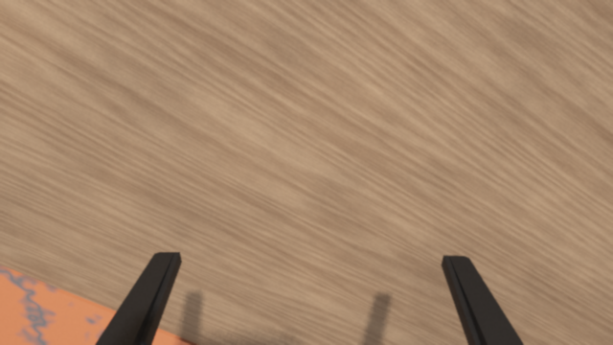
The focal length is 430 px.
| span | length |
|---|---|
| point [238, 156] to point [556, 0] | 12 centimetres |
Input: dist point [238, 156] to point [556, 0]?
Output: 12 centimetres
